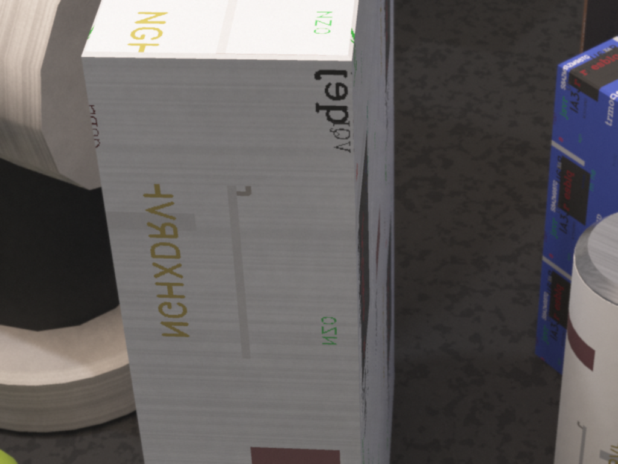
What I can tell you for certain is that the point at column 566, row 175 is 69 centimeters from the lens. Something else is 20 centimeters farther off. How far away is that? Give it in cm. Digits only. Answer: 89
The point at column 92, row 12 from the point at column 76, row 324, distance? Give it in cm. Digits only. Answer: 17.9
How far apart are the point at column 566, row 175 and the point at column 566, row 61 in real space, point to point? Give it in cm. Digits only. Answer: 5.6
